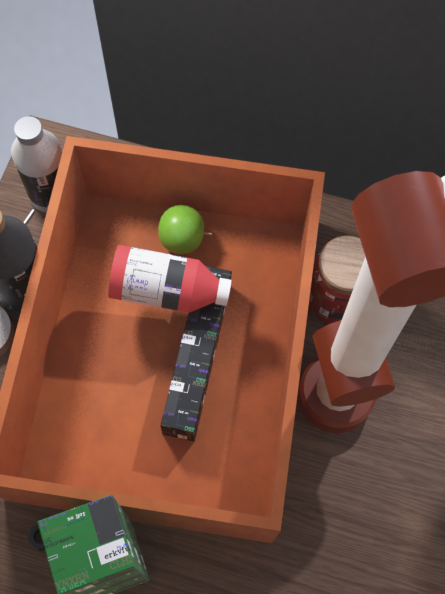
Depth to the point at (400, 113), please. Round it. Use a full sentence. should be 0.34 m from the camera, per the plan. The distance between the lens and the point at (400, 113) is 1.3 m.
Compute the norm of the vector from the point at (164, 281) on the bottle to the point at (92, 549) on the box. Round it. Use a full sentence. The vector from the point at (164, 281) on the bottle to the point at (92, 549) on the box has a length of 0.31 m.
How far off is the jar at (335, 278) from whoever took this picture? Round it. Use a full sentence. The range from the camera to the jar at (335, 278) is 0.92 m.
